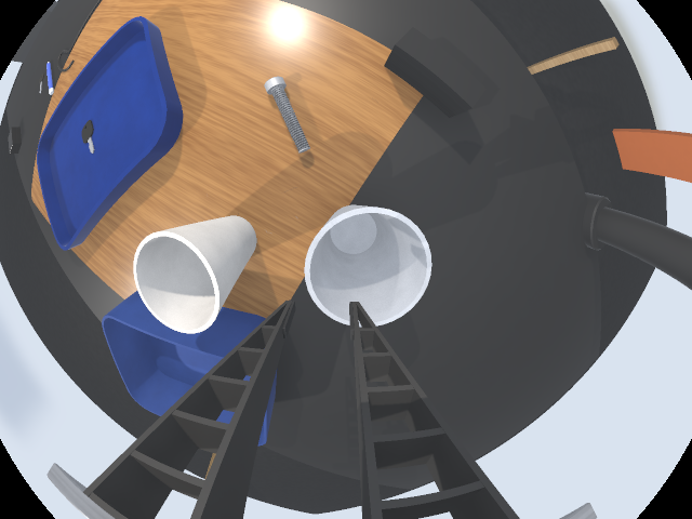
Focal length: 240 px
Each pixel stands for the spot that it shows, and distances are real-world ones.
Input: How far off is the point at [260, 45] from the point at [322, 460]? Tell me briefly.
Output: Around 67.3cm.
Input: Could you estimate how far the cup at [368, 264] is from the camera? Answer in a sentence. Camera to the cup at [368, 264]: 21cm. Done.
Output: It's 21cm.
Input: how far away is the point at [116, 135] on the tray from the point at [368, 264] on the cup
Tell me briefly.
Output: 33.5cm
